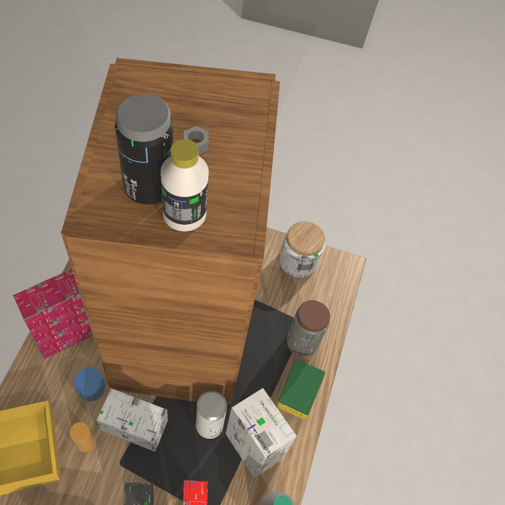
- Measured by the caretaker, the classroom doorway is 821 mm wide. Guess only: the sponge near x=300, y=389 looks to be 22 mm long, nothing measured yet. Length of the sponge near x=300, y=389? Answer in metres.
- About 0.102 meters
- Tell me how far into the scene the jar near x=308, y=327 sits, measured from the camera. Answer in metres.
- About 1.17 meters
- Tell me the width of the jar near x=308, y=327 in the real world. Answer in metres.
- About 0.063 meters
